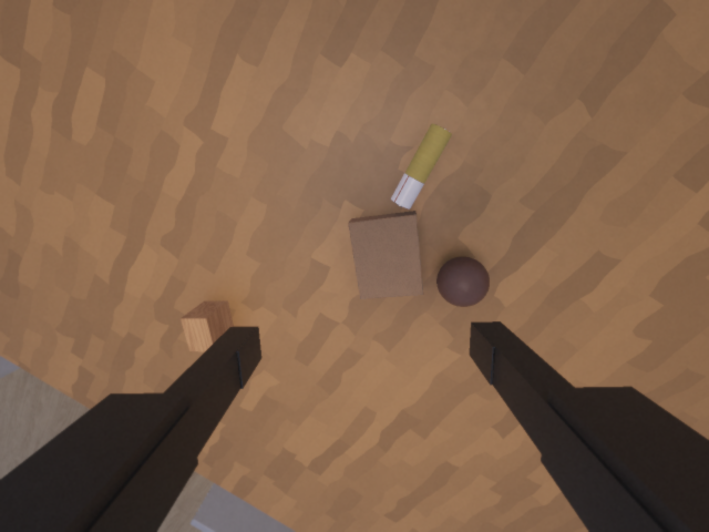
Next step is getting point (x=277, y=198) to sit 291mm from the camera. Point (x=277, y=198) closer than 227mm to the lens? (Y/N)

N

